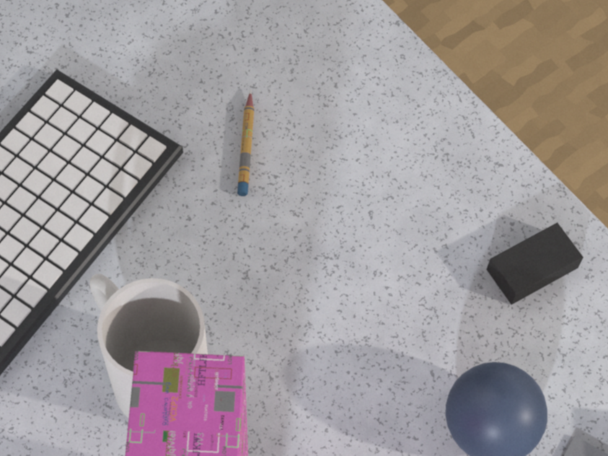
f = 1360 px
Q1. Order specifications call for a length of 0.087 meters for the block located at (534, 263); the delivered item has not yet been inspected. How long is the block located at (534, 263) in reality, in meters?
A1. approximately 0.067 meters

